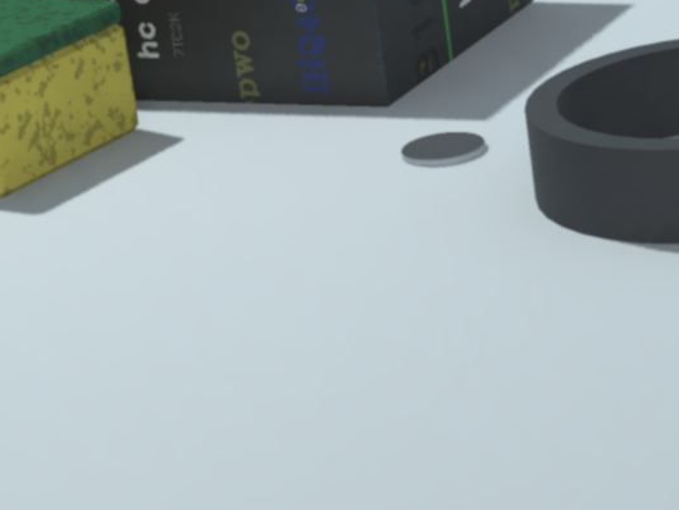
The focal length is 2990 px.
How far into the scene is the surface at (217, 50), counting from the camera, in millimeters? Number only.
864
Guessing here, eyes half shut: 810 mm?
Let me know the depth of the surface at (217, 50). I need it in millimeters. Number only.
864
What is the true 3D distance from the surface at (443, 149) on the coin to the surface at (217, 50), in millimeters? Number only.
98
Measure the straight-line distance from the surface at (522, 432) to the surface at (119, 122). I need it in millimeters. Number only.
259
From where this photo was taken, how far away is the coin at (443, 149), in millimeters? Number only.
797
